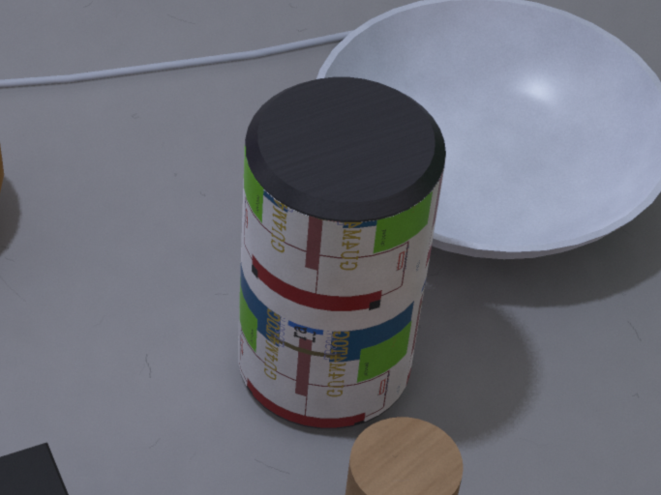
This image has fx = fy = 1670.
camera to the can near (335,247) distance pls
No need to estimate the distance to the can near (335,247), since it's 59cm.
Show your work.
Depth = 59.0 cm (as stated)
Answer: 59.0 cm
